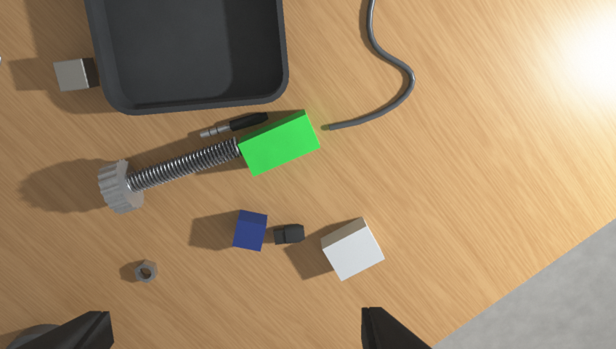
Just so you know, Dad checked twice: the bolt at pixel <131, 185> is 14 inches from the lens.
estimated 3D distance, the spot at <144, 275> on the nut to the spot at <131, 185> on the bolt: 4 inches
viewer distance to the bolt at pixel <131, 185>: 14 inches
